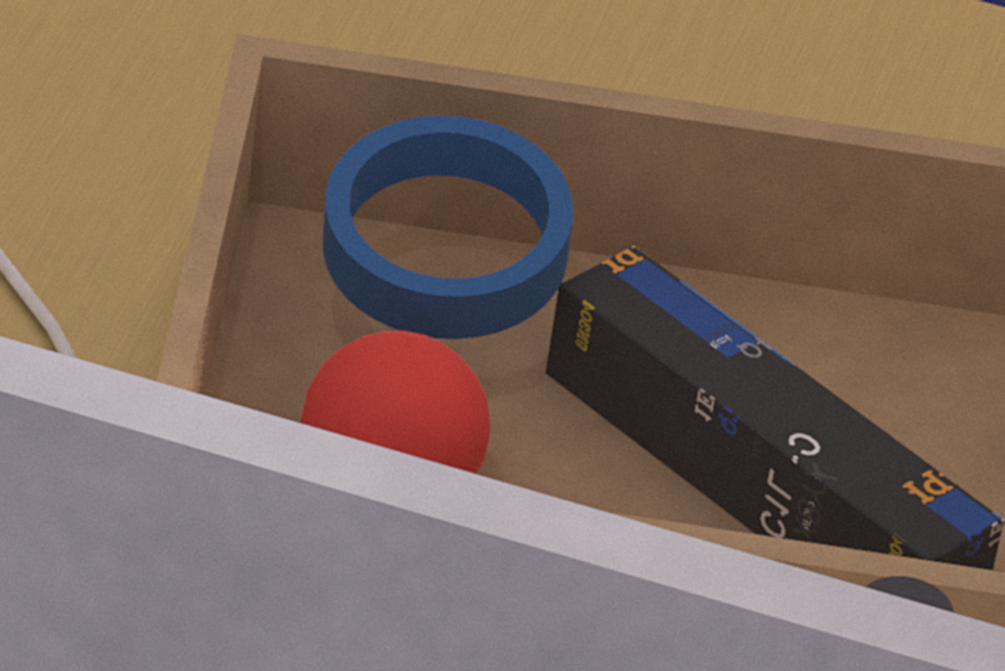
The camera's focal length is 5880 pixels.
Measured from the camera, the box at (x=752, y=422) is 2.2 metres away.
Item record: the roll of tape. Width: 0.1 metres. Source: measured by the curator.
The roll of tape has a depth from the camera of 2.4 metres.
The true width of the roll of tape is 0.1 metres.
